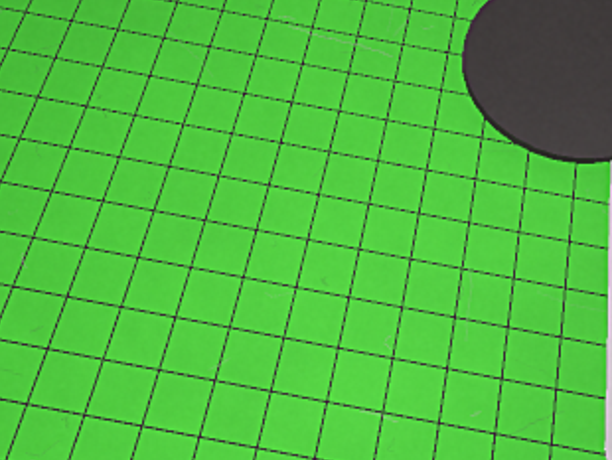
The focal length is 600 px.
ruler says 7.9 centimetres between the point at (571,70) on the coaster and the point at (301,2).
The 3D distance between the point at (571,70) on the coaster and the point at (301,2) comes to 7.9 centimetres.
